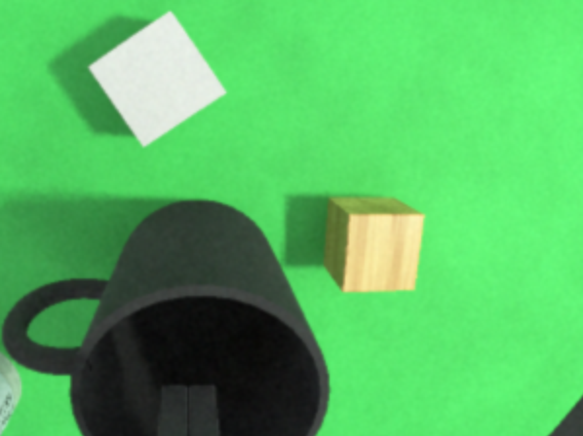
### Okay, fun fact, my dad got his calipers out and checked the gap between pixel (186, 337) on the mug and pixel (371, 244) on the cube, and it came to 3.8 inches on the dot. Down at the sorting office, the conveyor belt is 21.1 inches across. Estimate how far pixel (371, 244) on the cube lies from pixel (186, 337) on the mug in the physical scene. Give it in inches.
3.8

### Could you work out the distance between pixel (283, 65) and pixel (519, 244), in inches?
6.1

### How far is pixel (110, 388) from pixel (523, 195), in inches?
8.5

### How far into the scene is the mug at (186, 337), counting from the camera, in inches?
8.9

